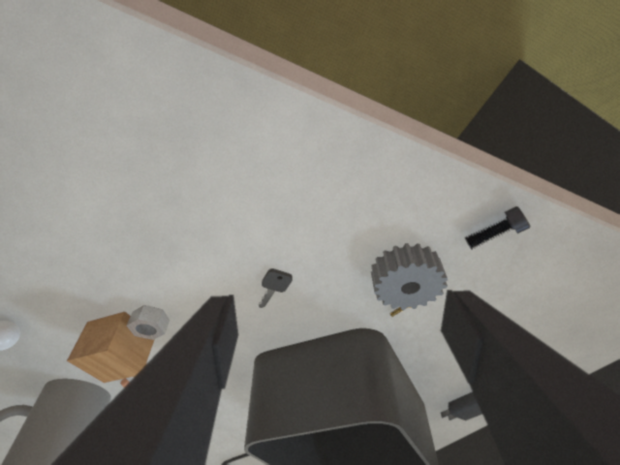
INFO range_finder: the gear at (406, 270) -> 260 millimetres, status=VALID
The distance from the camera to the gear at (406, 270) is 260 millimetres.
